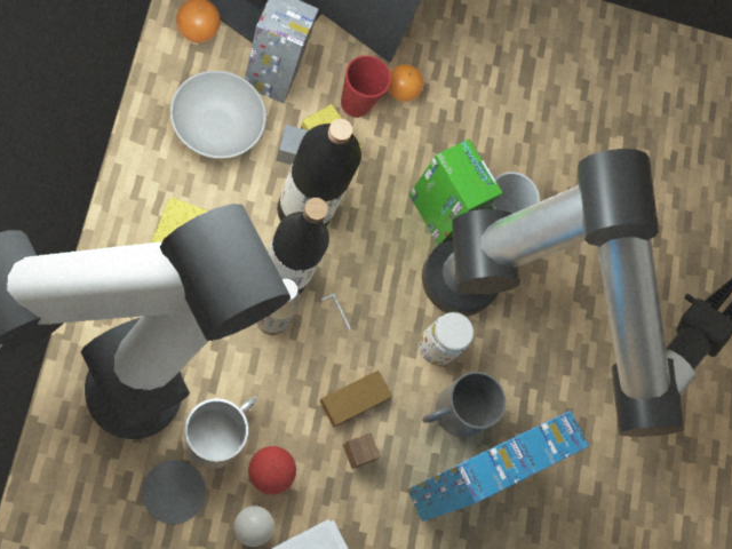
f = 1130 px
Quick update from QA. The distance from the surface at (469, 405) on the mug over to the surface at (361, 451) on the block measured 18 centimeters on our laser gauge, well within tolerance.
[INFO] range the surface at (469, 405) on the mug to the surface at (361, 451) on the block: 18 centimeters.
